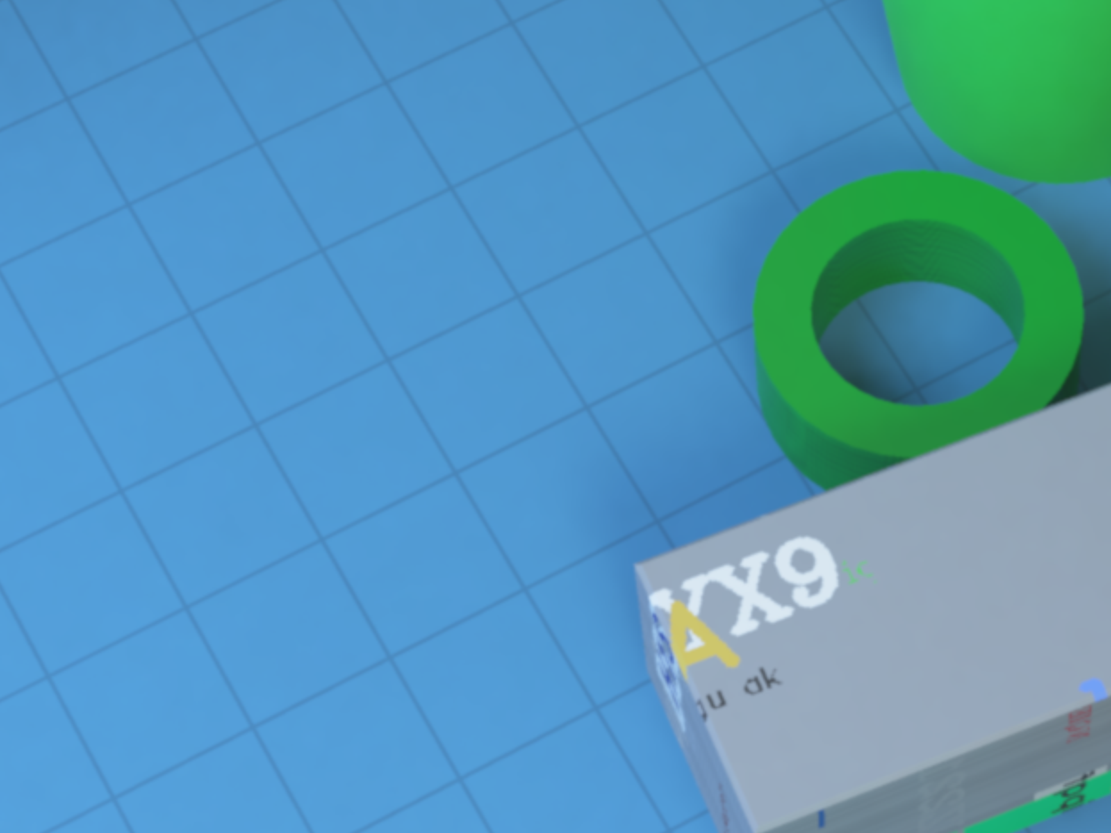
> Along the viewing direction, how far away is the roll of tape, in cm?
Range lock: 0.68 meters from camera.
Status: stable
The stated value is 68 cm.
